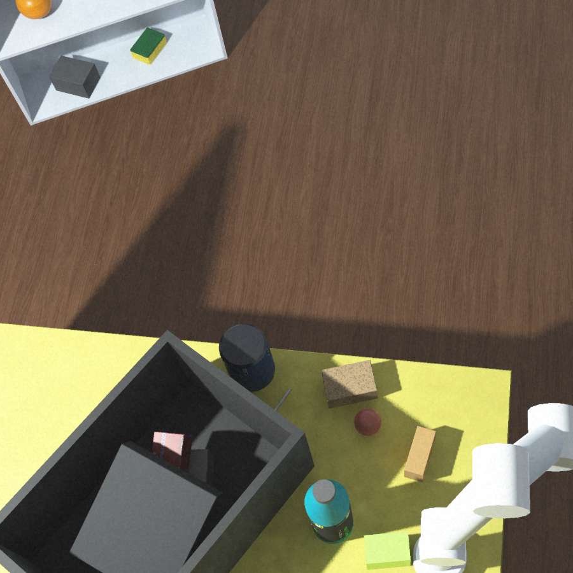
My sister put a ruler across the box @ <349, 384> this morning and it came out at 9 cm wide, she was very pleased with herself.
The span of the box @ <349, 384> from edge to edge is 9 cm.
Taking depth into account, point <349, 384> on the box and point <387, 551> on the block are 30 cm apart.
